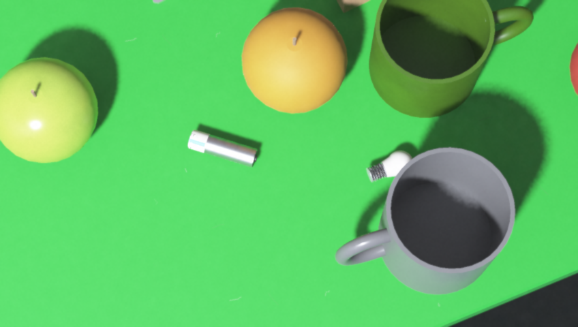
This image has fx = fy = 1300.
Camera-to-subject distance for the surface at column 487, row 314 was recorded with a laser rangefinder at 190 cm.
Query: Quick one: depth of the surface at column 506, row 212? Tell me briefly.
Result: 99 cm.
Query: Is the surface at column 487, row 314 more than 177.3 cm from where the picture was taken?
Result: yes
